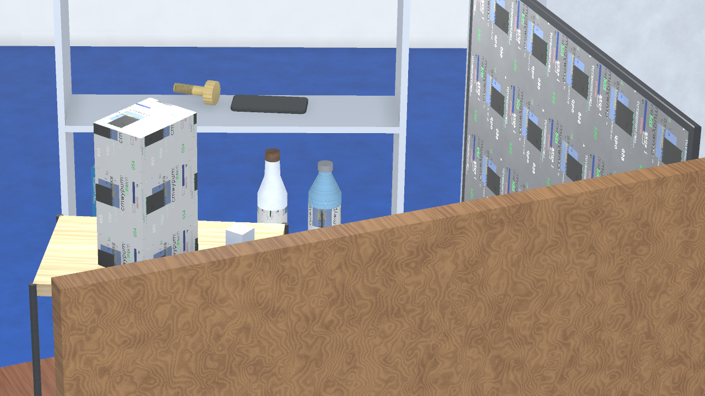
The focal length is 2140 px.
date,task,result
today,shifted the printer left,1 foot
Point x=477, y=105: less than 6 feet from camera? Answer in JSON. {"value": false}
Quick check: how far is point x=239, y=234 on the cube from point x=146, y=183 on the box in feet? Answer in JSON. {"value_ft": 0.5}
